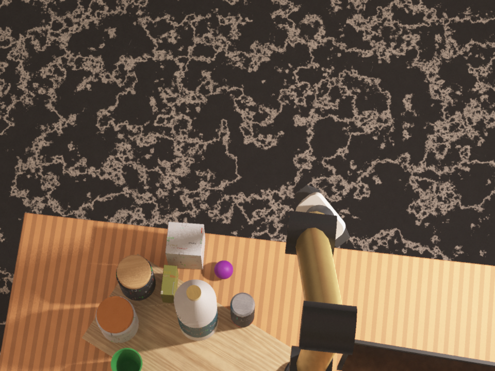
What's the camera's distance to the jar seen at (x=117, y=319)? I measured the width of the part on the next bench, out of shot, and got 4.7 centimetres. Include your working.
Real size ~ 8.3 cm
Opposite edges: (99, 326), (135, 312)
Size in pixels = sqrt((135 - 99)**2 + (326 - 312)**2) = 39 px
Focal length ~ 1310 px
Depth = focal length * real size / size in pixels = 1310 * 8.3 / 39 = 278.8 cm
